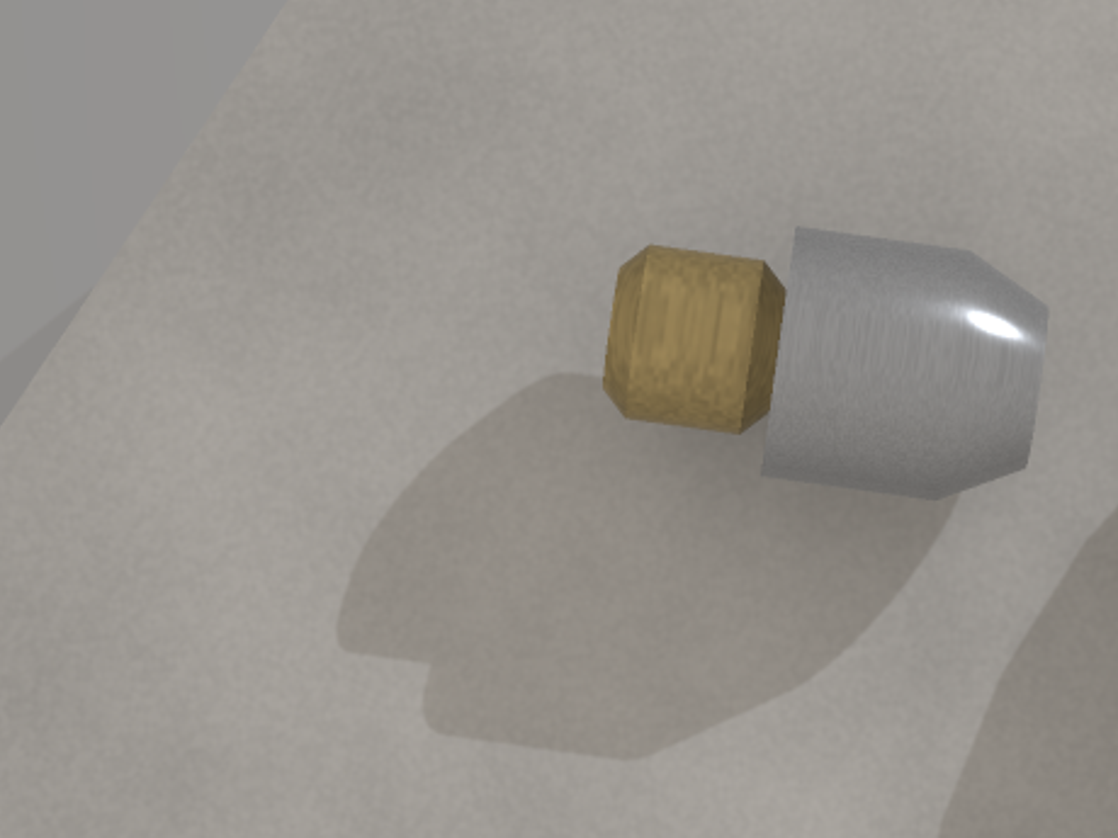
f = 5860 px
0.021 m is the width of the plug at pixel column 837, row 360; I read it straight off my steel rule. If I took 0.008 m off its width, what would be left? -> 0.013 m
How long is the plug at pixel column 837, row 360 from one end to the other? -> 0.036 m
